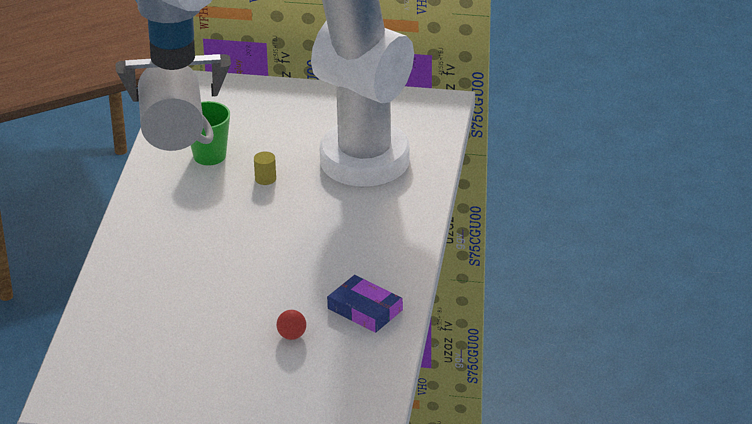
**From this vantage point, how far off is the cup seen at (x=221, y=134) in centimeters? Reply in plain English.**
323 cm, roughly.

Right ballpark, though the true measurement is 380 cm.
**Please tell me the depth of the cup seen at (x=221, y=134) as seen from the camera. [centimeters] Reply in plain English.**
It's 380 cm away.

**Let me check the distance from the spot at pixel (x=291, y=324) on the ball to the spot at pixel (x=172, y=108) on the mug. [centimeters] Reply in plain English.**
I get 43 cm.

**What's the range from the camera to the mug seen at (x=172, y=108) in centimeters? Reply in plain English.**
That's 322 cm.

